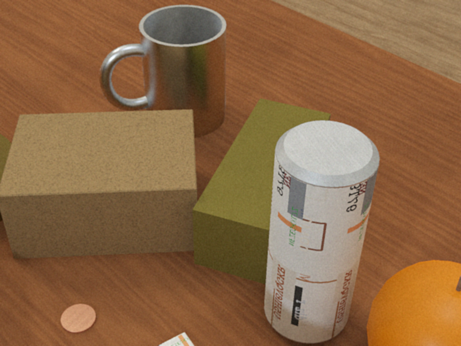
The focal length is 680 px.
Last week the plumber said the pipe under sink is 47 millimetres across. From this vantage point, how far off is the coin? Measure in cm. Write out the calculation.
True size ≈ 2.2 cm
Endpoints: (60, 322), (95, 315)
Size in pixels = √((95 − 60)² + (322 − 315)²) = 36 px
Depth = focal length × true size / size in pixels = 680 × 2.2 / 36 = 41.6 cm
